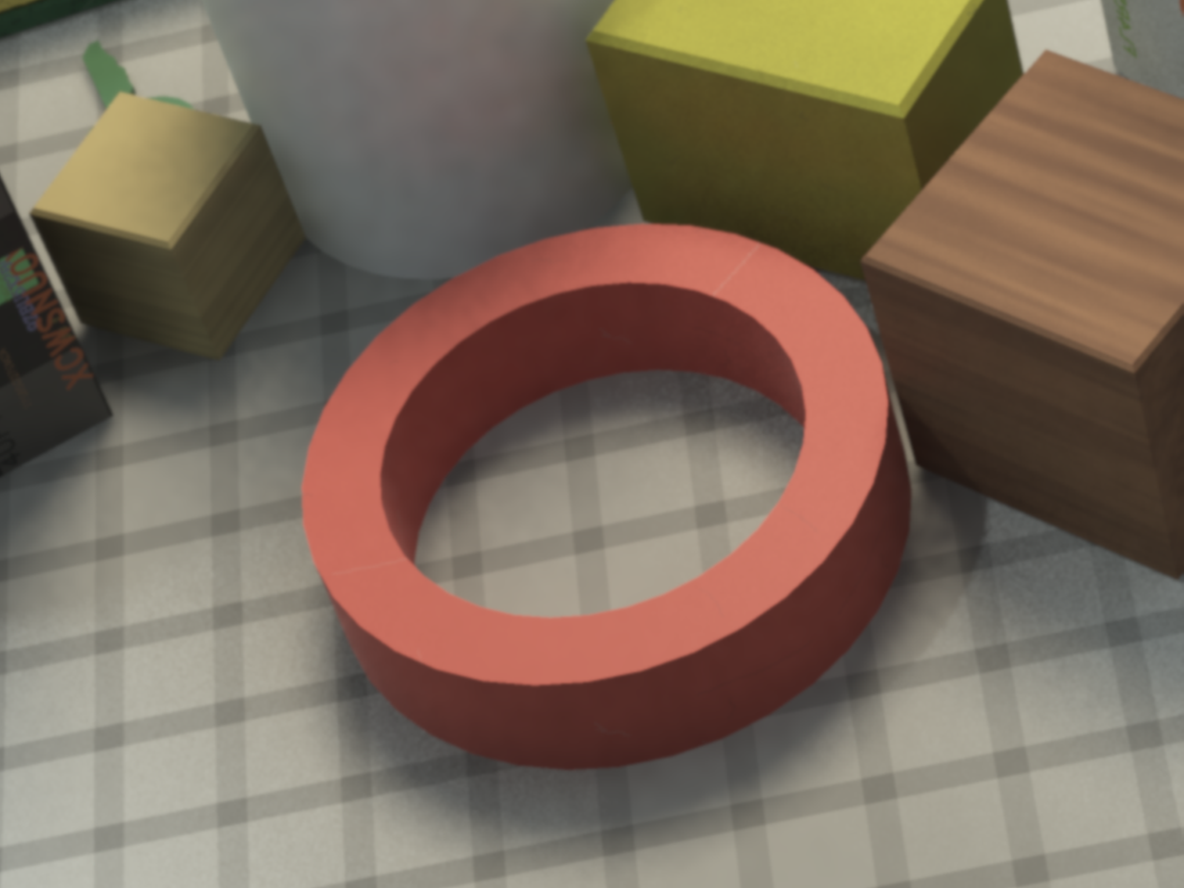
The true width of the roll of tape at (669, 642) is 102 millimeters.
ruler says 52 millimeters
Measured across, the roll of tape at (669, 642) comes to 52 millimeters.
